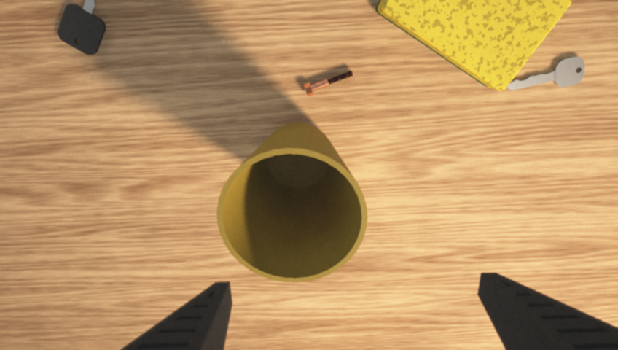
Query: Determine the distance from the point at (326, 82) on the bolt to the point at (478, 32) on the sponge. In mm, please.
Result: 102
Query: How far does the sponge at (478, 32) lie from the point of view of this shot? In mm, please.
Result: 234
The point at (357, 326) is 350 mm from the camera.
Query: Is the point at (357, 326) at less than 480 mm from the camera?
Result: Yes
